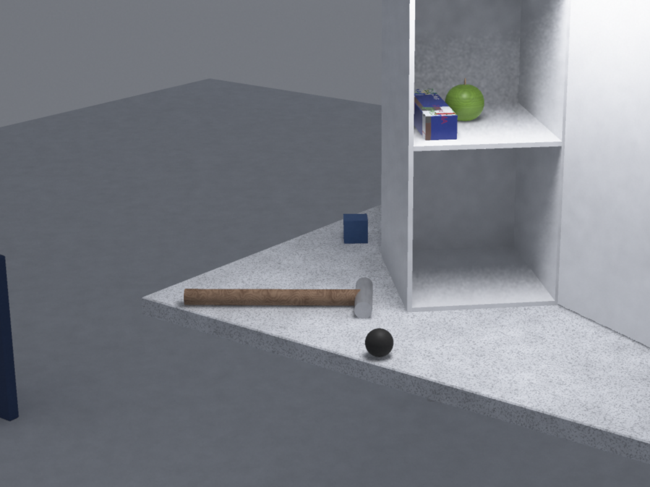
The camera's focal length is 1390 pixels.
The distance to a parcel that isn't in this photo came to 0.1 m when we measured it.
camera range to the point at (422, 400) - 3.99 m
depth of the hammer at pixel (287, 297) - 2.1 m
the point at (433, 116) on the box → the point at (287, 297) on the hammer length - 0.35 m
